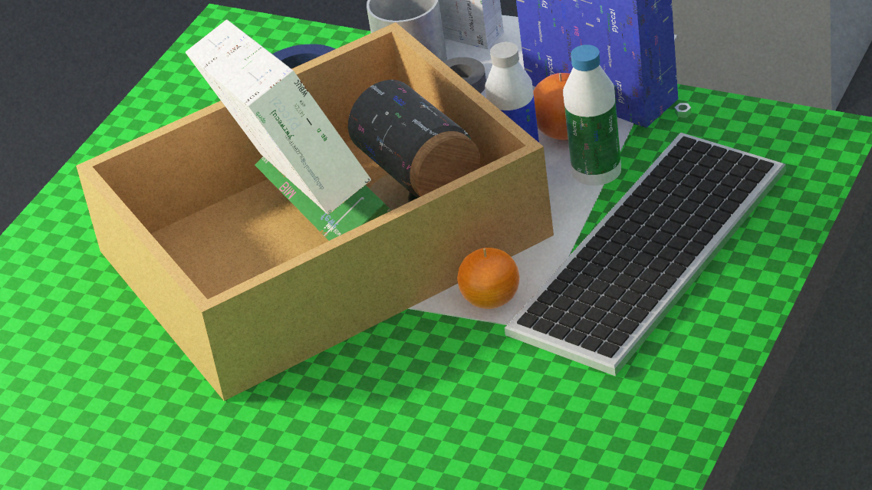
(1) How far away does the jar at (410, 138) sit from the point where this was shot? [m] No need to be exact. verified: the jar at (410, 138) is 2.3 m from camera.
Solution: 2.3 m from the camera.
